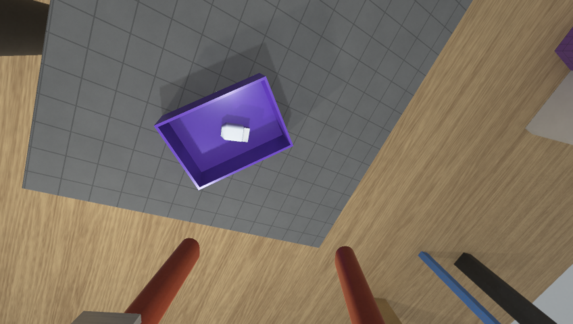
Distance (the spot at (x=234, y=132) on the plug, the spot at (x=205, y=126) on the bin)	0.045 m
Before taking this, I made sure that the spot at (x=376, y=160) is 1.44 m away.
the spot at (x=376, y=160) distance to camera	1.44 m
